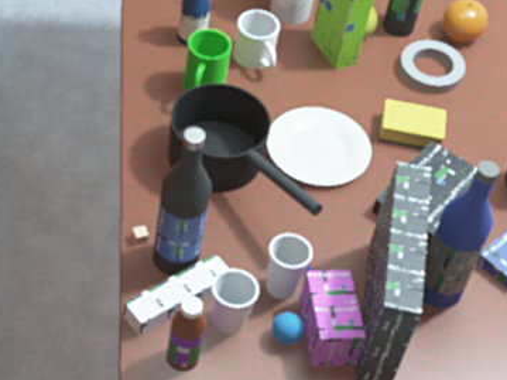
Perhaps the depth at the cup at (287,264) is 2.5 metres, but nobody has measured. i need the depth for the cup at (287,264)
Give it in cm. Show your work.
True span ≈ 10.3 cm
Endpoints: (286, 298), (292, 234)
Span in pixels = √((292 - 286)² + (298 - 234)²) = 64 px
Focal length ≈ 1360 px
Distance from the camera = focal length × true span / span in pixels = 1360 × 10.3 / 64 = 218.9 cm
